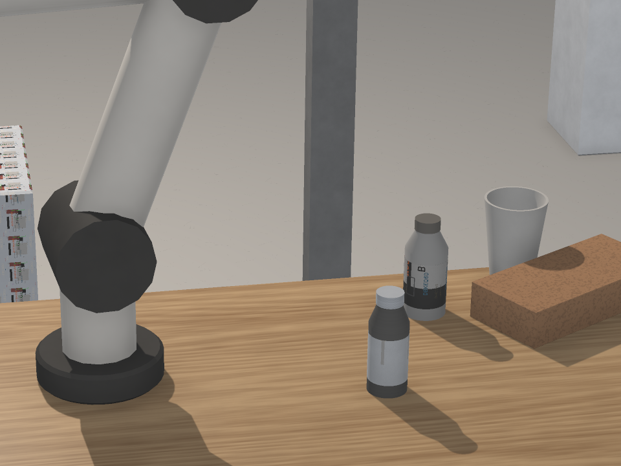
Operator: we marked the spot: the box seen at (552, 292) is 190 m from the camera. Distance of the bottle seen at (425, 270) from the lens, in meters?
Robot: About 2.11 m
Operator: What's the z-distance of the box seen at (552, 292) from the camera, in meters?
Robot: About 2.1 m, going by the photo. Is 190 m a typo?
